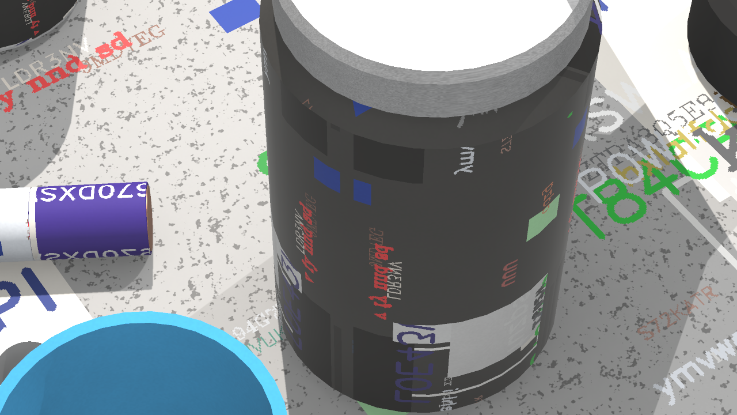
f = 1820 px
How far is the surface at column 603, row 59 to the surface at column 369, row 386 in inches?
5.8 in.
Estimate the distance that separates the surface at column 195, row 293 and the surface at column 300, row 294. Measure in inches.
2.2 in.
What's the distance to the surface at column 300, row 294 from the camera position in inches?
18.5 in.
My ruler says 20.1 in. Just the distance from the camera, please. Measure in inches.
20.1 in.
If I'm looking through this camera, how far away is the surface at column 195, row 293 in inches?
22.1 in.
